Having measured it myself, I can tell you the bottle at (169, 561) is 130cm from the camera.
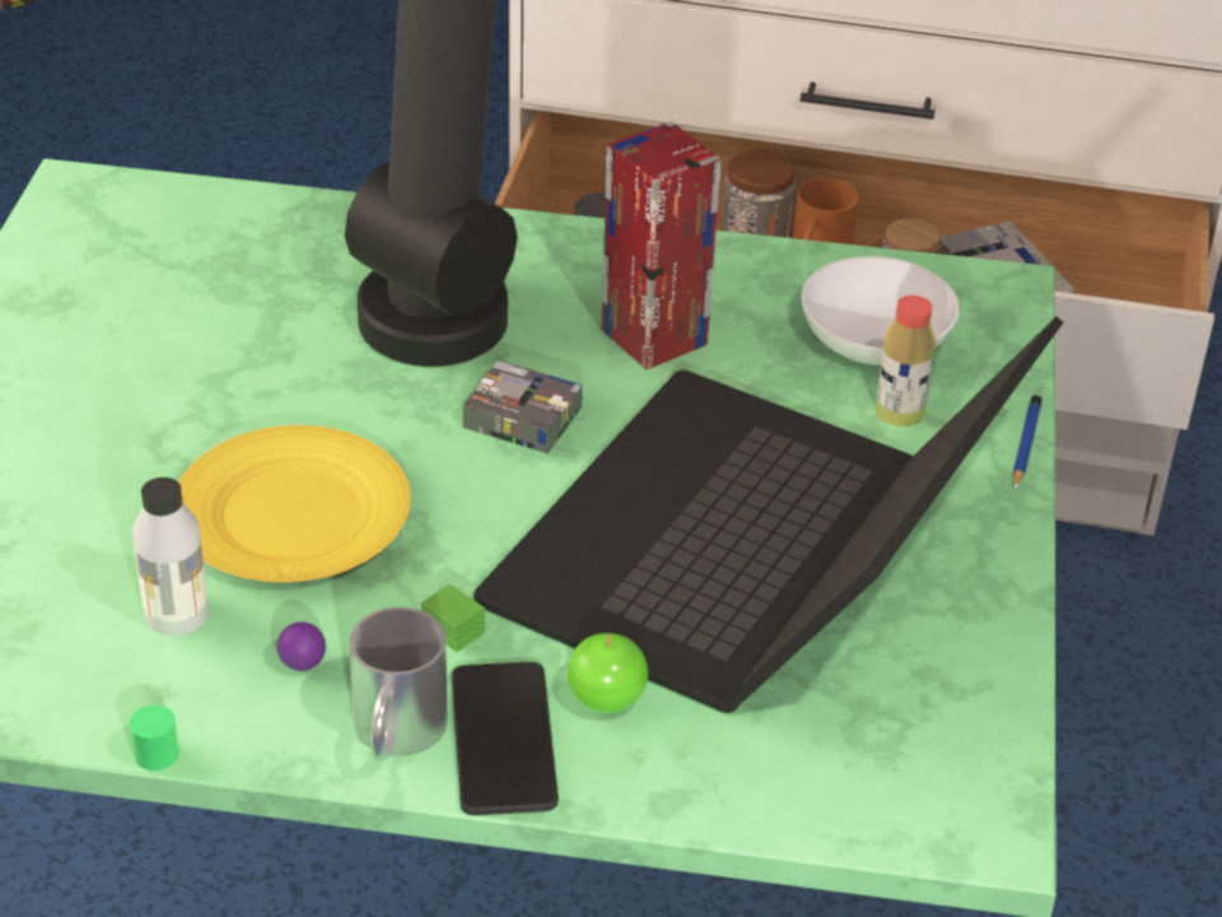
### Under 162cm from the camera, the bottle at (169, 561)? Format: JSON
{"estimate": true}

